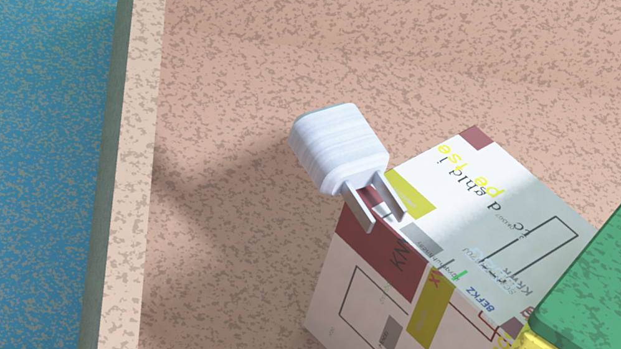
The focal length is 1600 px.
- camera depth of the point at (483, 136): 22.4 in
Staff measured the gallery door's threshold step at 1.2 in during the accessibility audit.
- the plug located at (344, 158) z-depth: 20.6 in
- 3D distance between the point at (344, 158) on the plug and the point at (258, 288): 3.6 in
